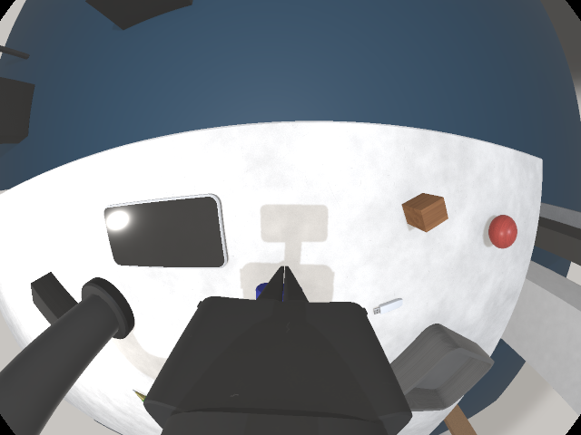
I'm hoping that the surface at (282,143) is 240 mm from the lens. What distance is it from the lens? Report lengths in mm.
178
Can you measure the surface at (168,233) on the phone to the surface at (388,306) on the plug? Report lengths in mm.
239
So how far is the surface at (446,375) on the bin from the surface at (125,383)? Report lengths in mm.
620
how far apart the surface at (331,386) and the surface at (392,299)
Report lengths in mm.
198
